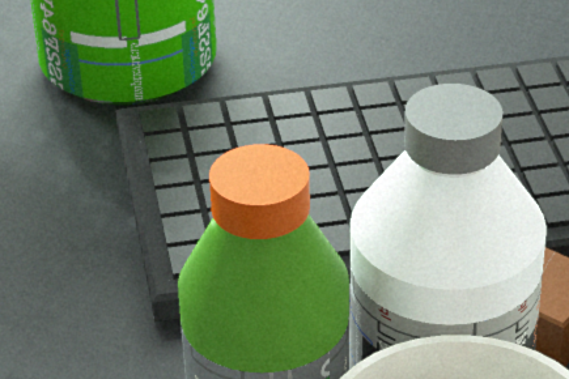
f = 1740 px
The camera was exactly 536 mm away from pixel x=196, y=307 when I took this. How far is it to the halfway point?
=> 268 mm.
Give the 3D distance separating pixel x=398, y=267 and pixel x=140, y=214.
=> 196 mm.
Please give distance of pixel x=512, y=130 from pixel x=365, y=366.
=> 238 mm.
